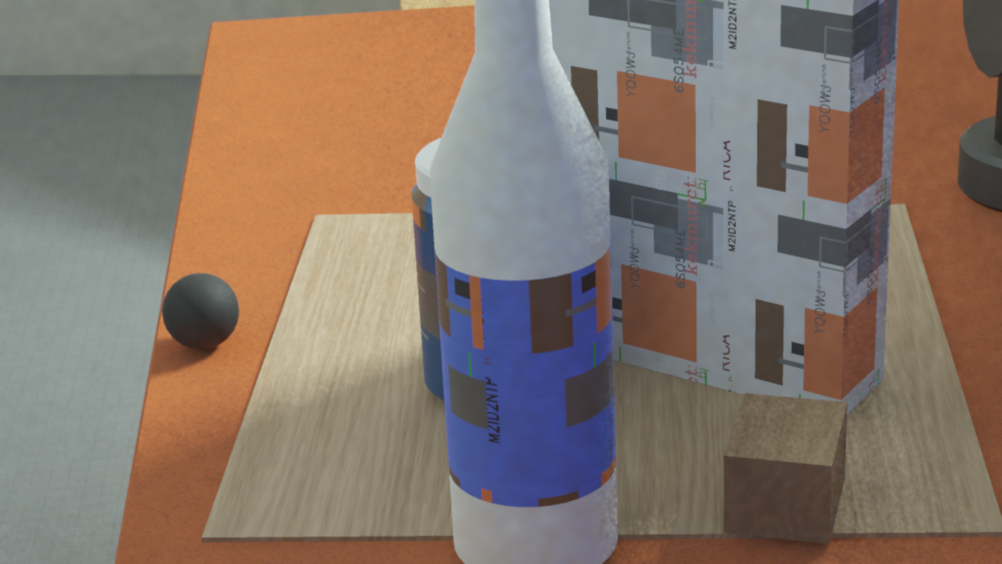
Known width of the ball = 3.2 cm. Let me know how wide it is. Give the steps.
Physical size ≈ 3.2 cm (as stated)
No estimate is needed, so the answer is 3.2 cm.
